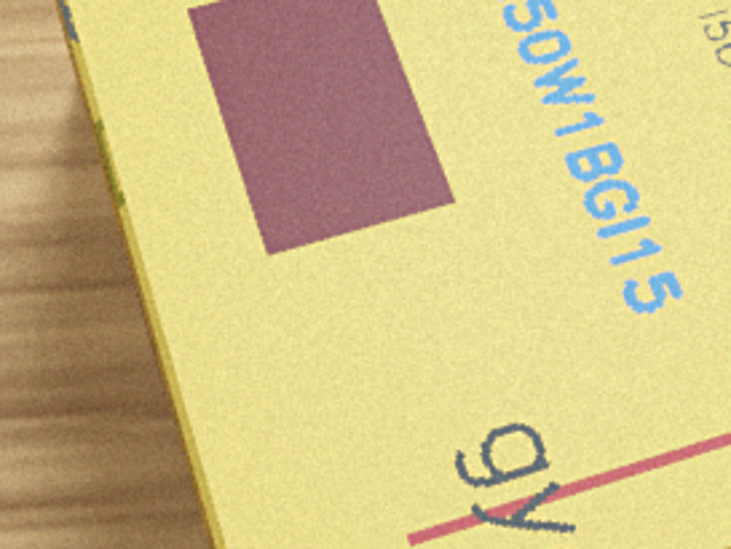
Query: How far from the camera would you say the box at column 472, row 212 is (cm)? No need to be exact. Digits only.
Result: 18
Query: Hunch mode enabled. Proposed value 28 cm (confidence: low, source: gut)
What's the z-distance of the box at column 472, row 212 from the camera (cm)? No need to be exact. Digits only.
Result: 18
